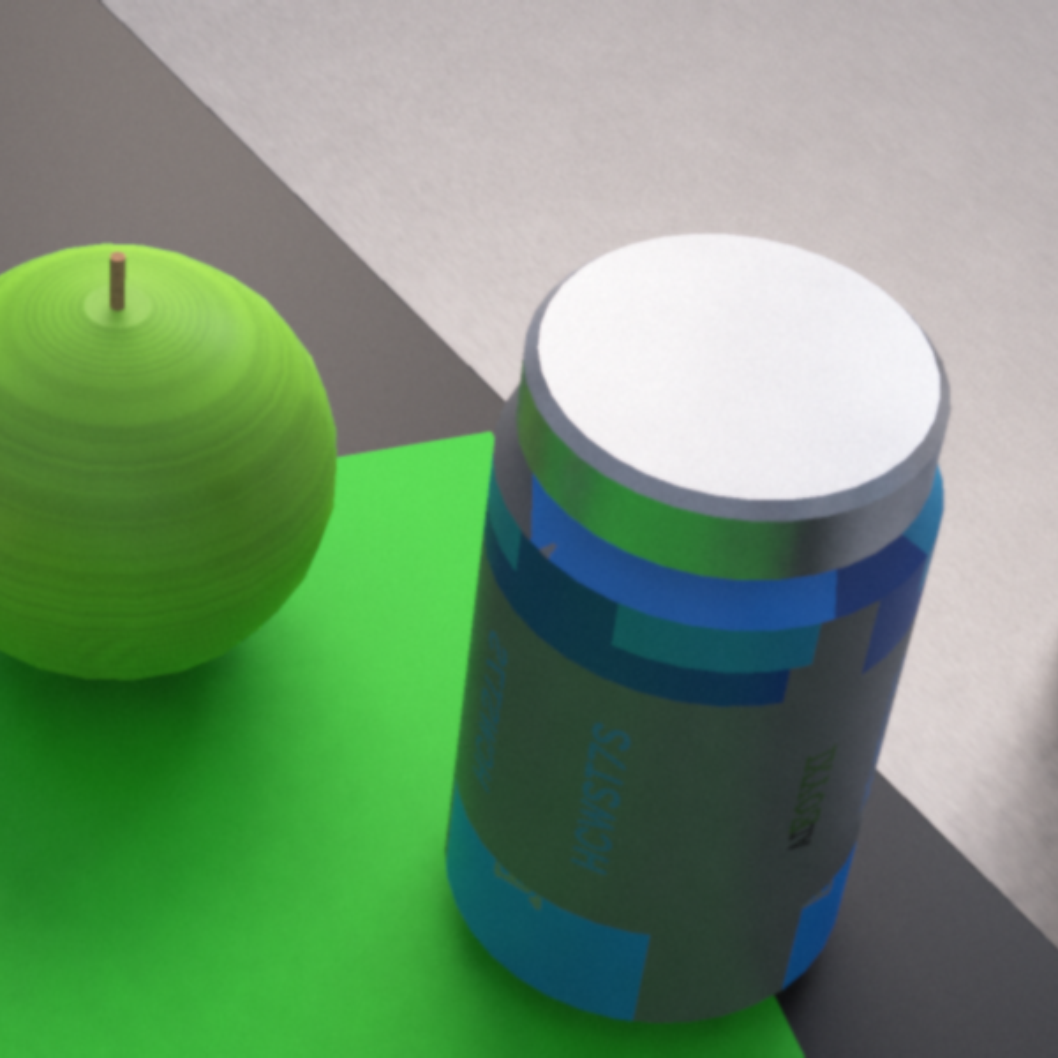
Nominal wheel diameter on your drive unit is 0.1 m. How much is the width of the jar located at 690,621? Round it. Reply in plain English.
My estimate is 0.06 m.
